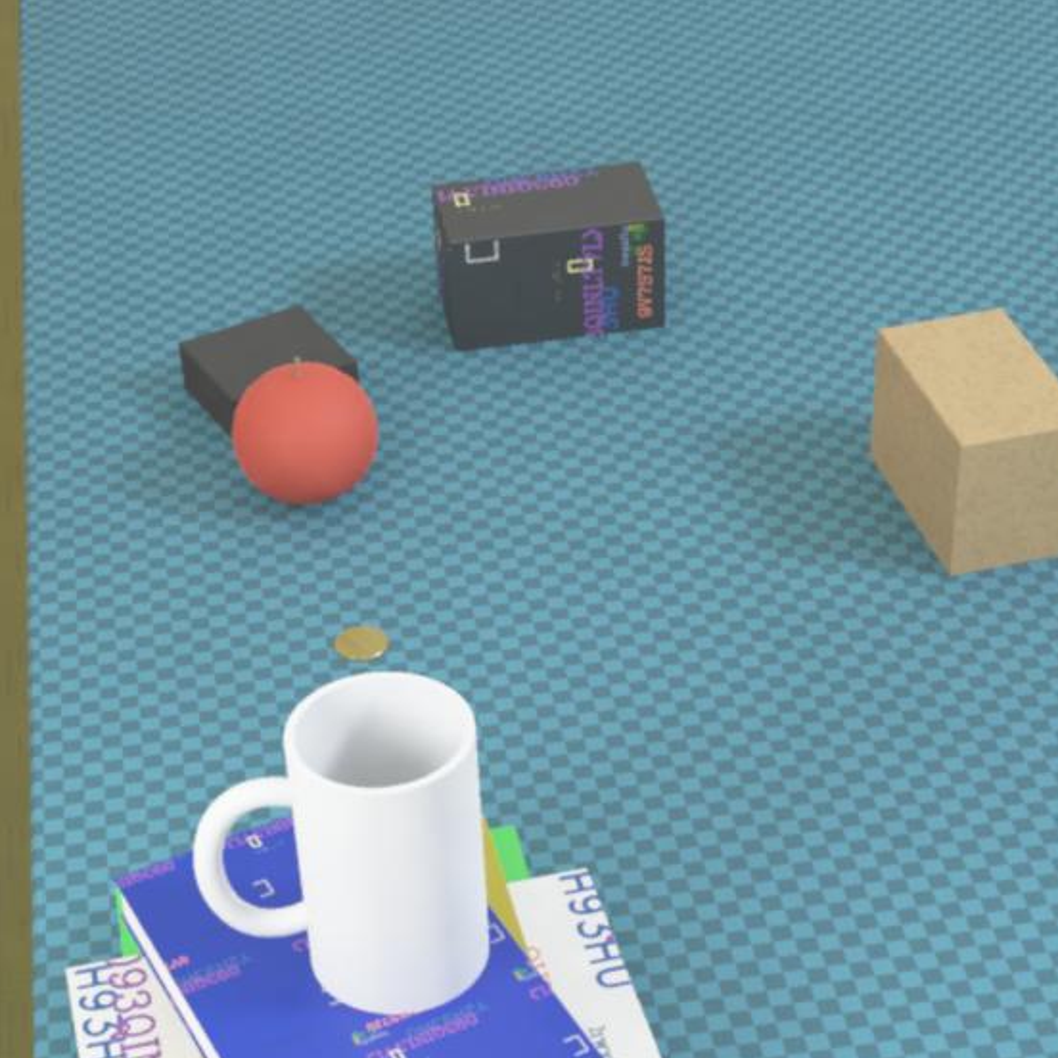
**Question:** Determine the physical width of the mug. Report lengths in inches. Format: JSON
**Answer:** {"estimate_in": 4}

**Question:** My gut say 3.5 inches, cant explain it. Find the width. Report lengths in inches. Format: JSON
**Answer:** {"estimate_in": 4}

